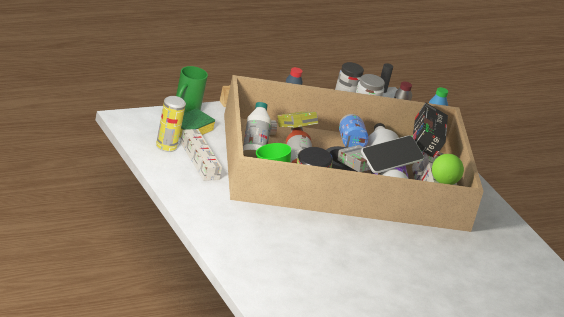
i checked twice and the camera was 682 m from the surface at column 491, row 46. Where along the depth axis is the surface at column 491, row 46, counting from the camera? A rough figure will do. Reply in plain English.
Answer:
Roughly 682 cm. The 682 m figure must have the wrong number or unit.
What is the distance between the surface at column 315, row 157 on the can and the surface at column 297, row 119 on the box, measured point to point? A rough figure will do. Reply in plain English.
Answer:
About 17 cm.
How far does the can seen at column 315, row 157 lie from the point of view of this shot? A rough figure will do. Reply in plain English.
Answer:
Close to 431 cm.
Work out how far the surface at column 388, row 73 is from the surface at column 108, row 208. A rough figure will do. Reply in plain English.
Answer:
It's about 103 cm.
